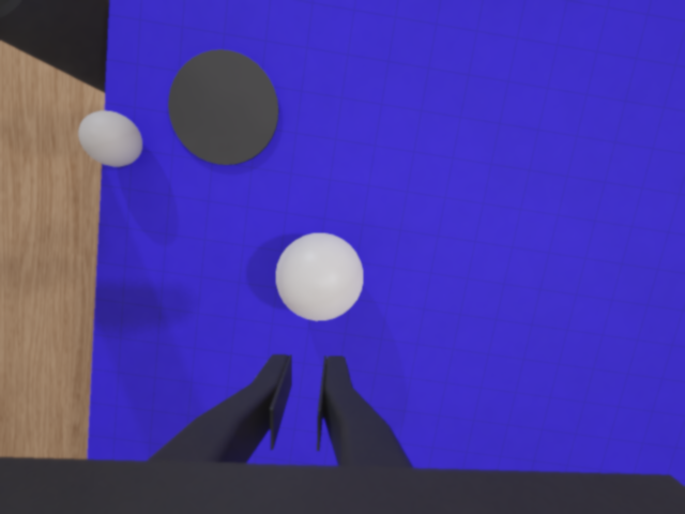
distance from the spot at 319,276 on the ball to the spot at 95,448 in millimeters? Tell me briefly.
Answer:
They're about 287 mm apart.
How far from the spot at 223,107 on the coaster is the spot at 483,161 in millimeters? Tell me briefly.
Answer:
Somewhere around 218 mm.
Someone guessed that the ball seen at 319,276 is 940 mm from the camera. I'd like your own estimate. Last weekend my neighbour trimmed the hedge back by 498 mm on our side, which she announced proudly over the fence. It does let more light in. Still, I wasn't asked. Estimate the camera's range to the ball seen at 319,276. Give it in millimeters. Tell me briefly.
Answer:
The ball seen at 319,276 sits about 220 mm away.
